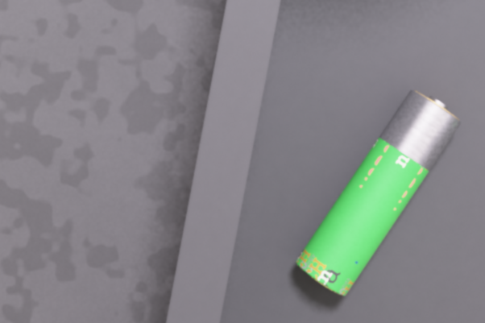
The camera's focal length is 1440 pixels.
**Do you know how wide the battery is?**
It measures about 14 mm.

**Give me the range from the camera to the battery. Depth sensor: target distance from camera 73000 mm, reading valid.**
It looks closer to 335 mm, so I'd double-check that 73000 mm.

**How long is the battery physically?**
51 mm.

